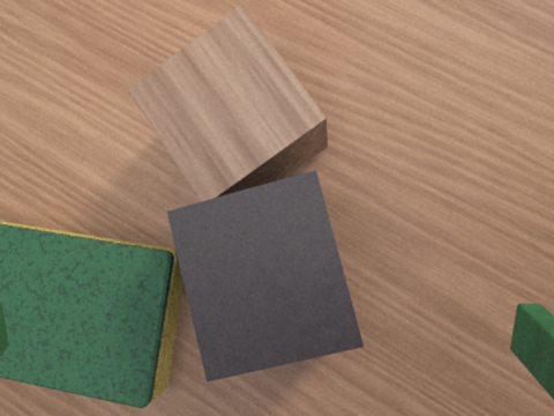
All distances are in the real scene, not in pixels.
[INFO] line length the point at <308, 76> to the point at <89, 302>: 12 cm
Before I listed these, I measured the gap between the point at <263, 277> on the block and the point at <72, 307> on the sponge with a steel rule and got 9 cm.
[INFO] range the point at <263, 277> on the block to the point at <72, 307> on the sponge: 9 cm
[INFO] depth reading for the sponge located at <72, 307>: 20 cm
